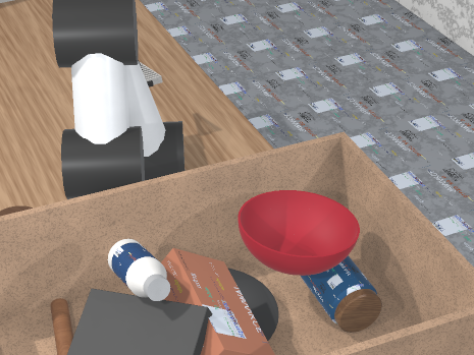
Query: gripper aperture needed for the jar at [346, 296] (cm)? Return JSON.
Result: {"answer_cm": 6.9}
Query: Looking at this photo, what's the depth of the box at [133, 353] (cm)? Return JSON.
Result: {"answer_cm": 115.5}
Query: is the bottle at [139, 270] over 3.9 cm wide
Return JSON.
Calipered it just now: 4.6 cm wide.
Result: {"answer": true}
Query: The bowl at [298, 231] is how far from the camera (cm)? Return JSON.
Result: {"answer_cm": 138.6}
